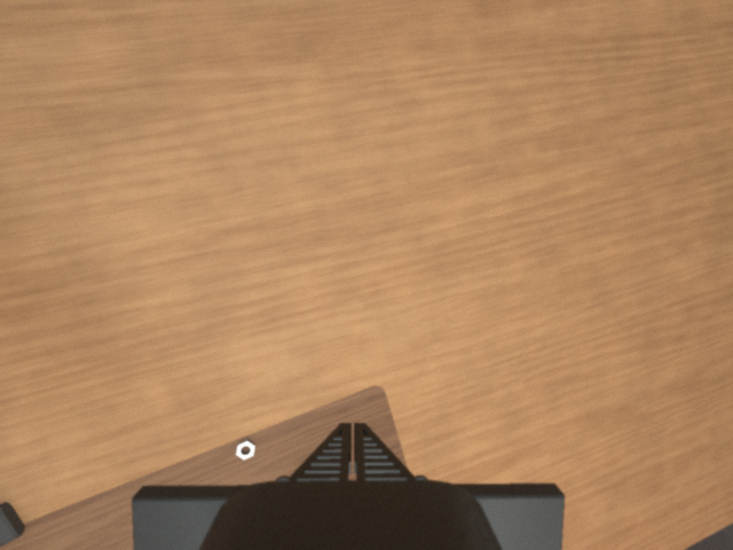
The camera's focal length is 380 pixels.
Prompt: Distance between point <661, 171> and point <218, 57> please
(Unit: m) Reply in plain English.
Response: The distance from point <661, 171> to point <218, 57> is 0.555 m.

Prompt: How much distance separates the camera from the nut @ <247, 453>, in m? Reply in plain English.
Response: In camera coordinates, the nut @ <247, 453> has a depth of 0.393 m.

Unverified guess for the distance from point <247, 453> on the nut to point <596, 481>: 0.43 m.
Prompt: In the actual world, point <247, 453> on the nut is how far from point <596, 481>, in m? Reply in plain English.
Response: Going straight from point <247, 453> on the nut to point <596, 481> covers 0.455 m.

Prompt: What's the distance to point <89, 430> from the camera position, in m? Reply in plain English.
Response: In camera coordinates, point <89, 430> has a depth of 0.36 m.

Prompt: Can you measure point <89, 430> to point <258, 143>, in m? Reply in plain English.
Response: As the crow flies, point <89, 430> to point <258, 143> is 0.315 m.

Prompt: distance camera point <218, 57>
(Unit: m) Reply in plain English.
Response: The depth at point <218, 57> is 0.367 m.

